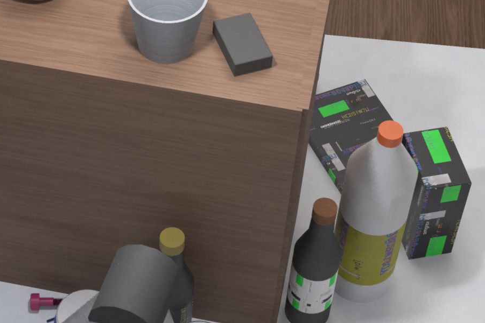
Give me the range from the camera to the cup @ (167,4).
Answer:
about 5.6 feet
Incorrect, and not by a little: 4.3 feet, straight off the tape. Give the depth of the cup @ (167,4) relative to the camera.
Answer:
4.3 feet
